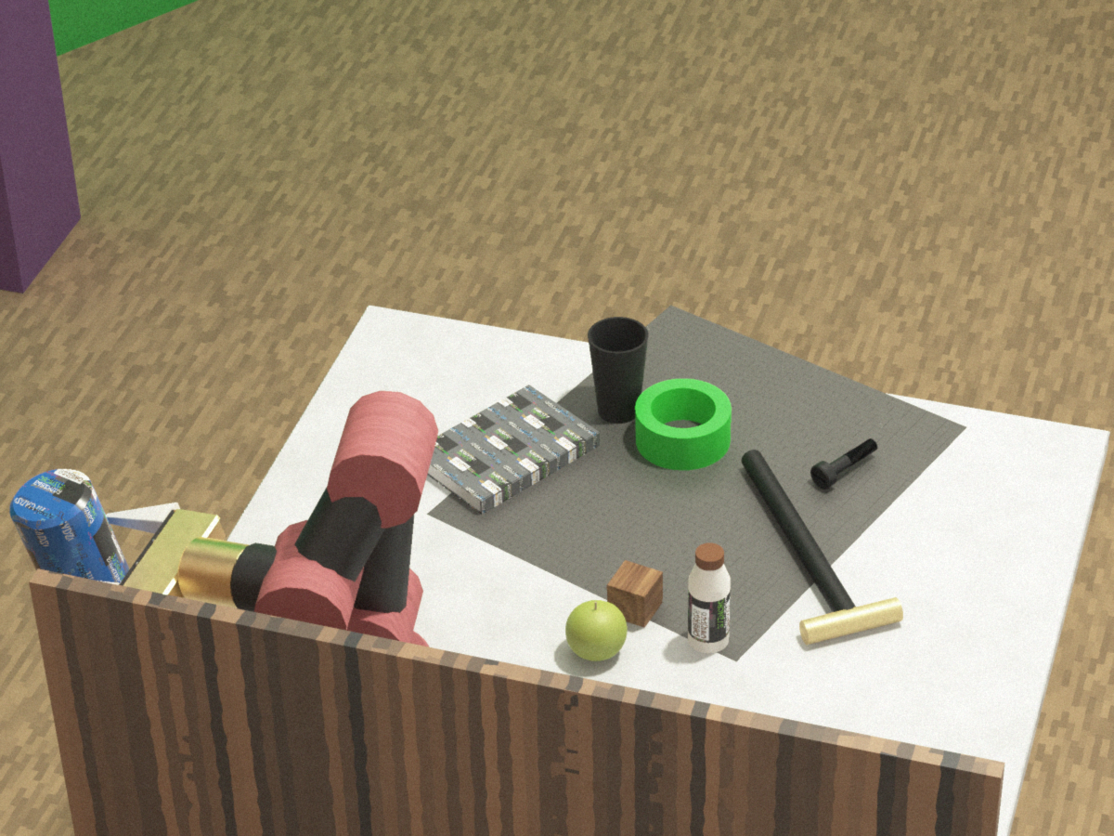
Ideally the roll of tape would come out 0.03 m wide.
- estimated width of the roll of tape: 0.11 m
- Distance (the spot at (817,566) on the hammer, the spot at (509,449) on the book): 0.4 m
